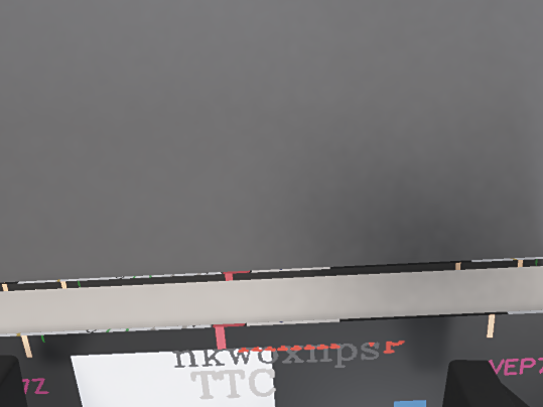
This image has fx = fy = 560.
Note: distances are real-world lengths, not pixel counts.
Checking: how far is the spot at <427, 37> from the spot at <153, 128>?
~6.2 centimeters.
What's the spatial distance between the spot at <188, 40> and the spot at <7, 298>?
~7.6 centimeters.
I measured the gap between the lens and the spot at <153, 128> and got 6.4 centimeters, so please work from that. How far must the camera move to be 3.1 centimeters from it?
3.3 centimeters.
